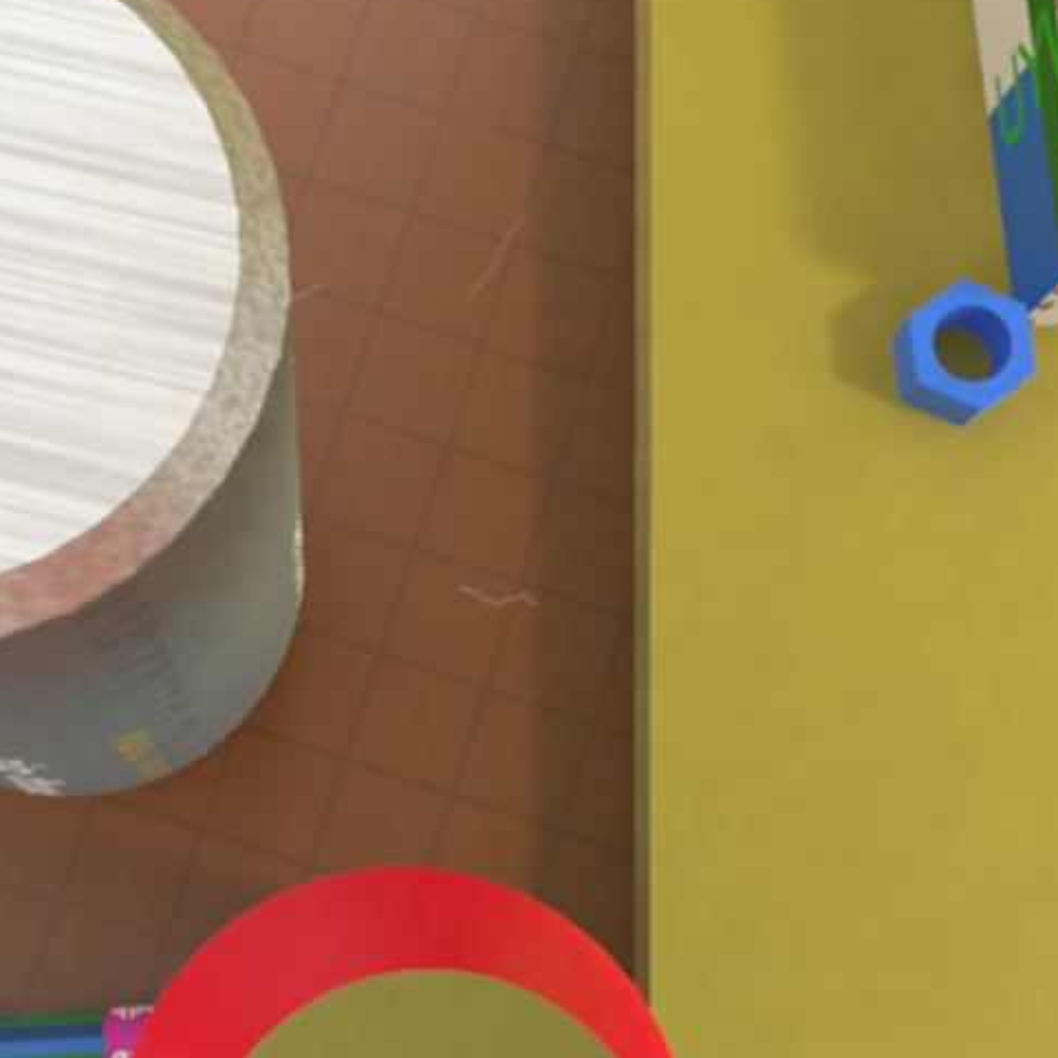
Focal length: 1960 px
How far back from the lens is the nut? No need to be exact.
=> 27 cm
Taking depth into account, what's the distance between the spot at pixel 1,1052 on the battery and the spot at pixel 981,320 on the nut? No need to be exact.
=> 17 cm
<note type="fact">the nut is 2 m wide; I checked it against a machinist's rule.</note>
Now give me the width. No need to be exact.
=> It looks closer to 2 cm, so I'd double-check that 2 m.
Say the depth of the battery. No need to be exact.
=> 27 cm
